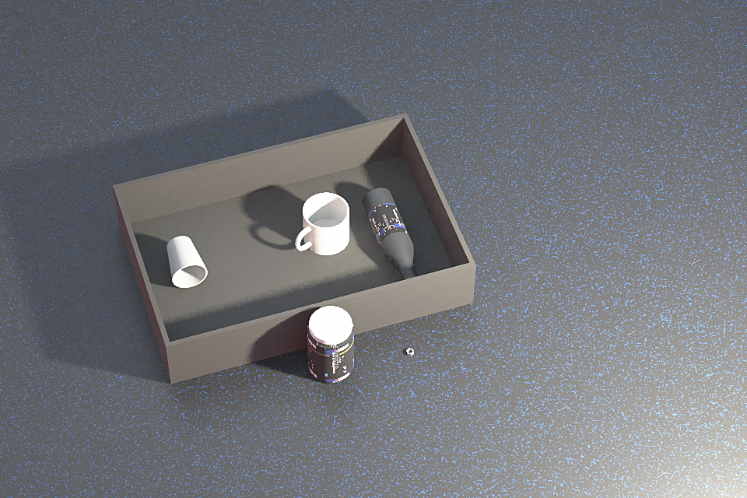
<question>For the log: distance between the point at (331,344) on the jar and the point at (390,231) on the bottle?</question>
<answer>Approximately 0.34m.</answer>
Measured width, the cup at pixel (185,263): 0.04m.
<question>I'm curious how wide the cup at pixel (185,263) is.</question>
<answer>0.04m.</answer>
